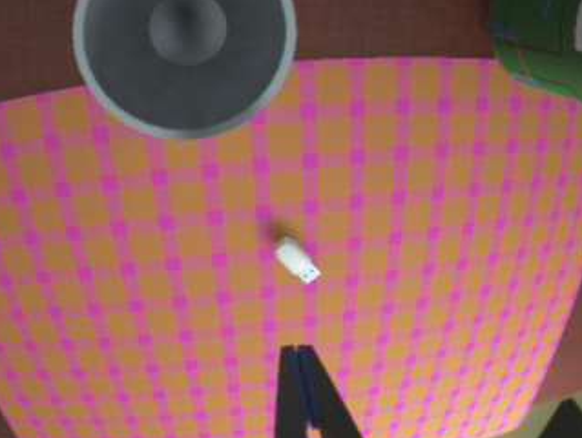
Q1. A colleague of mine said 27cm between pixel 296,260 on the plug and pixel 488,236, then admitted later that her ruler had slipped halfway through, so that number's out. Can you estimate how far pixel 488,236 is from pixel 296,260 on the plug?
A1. Just about 15cm.

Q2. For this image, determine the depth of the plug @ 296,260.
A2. 27.7cm, roughly.

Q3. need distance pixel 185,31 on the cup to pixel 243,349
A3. Roughly 21.6cm in a straight line.

